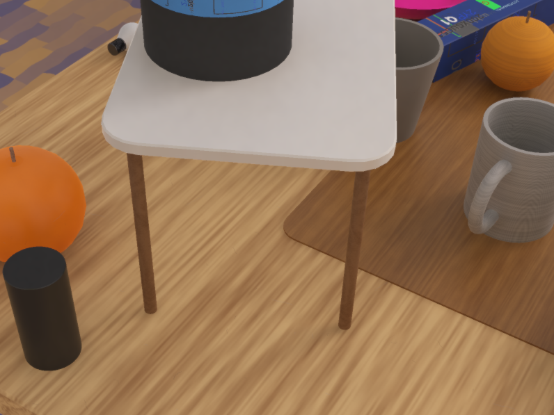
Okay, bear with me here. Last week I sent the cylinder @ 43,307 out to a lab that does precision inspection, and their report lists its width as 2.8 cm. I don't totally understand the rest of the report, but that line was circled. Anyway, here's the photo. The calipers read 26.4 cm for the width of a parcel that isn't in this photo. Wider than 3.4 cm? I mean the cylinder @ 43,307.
No.
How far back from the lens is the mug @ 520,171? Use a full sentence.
The camera sees the mug @ 520,171 at a depth of 49.2 cm.
